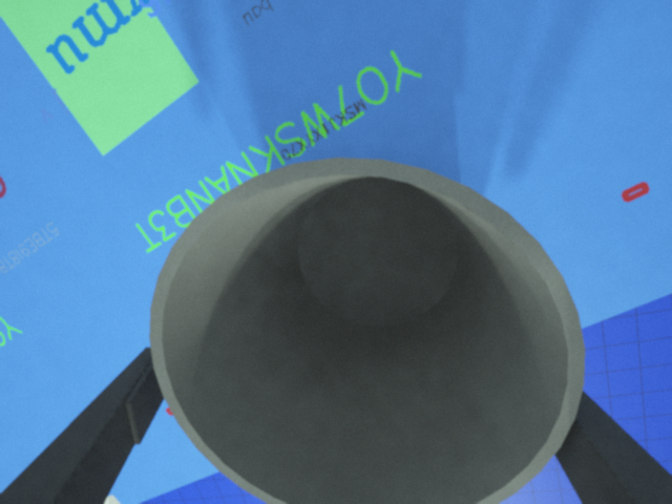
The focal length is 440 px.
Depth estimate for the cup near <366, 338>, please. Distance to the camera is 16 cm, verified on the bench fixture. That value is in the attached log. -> 16 cm
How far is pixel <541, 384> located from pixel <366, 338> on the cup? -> 7.4 cm
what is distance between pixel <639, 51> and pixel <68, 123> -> 18.9 cm
